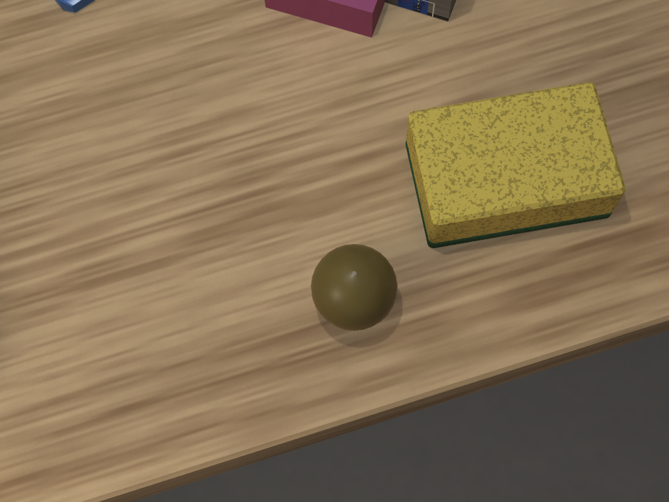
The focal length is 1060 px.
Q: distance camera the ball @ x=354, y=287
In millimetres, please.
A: ~470 mm
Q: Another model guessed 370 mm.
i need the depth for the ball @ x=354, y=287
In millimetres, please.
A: ~470 mm
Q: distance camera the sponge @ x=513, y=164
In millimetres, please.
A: ~495 mm
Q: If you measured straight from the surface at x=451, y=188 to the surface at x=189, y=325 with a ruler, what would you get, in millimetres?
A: ~139 mm
